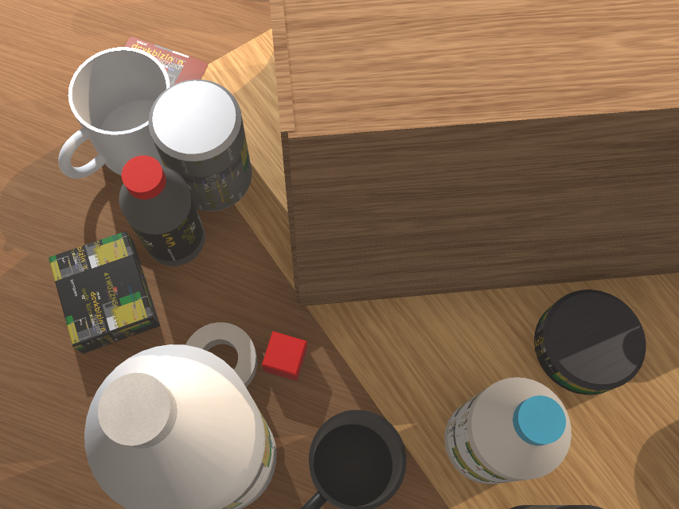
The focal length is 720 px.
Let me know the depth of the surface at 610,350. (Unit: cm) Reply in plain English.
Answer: It's roughly 59.5 centimeters from the lens.
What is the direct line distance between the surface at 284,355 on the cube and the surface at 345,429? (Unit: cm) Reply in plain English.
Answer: Roughly 8 centimeters in a straight line.
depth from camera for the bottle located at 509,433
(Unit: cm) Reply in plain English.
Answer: About 47.2 centimeters from the camera.
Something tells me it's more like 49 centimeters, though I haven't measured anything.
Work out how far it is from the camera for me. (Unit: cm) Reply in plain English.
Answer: 47.2 centimeters.
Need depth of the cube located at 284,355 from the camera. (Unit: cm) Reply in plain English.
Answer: It's 59.1 centimeters away.
